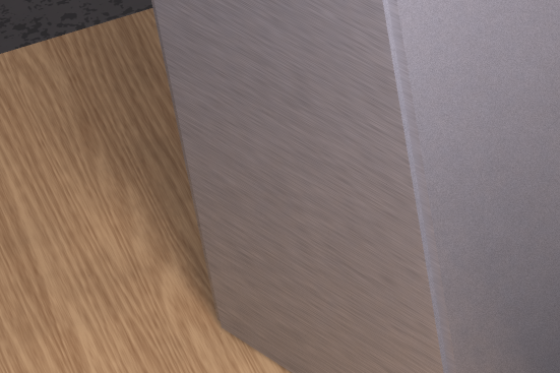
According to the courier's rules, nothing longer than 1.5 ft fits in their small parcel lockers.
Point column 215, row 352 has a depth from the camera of 8.2 ft.
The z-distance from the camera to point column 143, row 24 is 9.3 ft.
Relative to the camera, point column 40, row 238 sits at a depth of 8.7 ft.
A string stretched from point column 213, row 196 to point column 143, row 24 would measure 1.4 ft.
